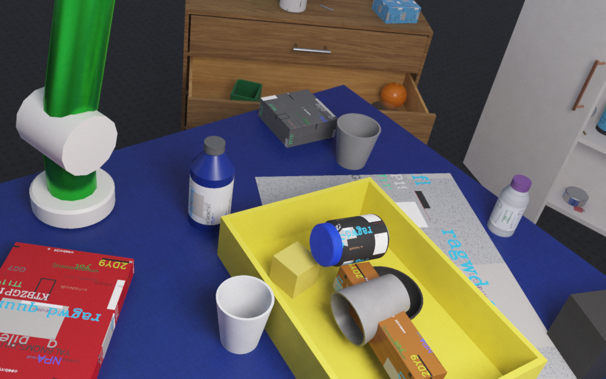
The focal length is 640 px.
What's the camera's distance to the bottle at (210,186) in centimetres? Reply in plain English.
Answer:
The depth is 92 cm.
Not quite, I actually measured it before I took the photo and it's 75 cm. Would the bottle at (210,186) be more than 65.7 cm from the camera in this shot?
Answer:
yep
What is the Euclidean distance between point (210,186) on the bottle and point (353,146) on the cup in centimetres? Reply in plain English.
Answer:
Straight line: 24.5 cm.
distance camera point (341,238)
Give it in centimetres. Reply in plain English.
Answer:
It's 68.3 cm away.
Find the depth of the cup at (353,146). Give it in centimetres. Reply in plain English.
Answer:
90.8 cm from the camera.
